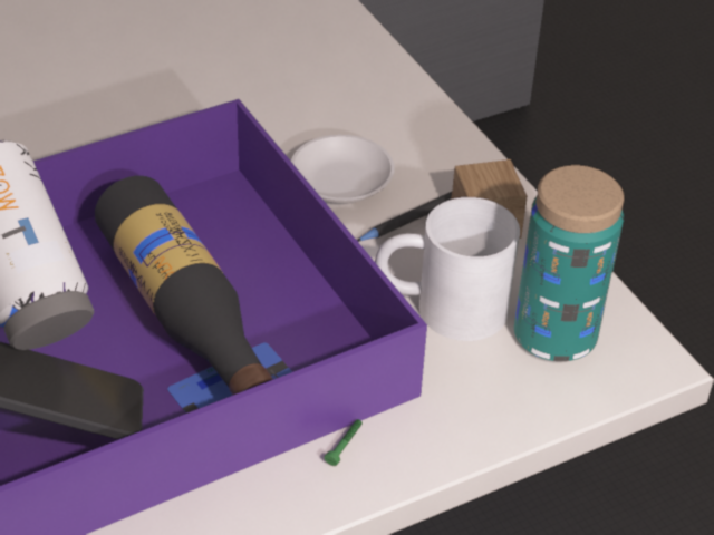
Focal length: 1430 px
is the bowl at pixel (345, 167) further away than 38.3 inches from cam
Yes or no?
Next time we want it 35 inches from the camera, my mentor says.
yes

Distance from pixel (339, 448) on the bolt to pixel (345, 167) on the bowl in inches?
12.5 inches

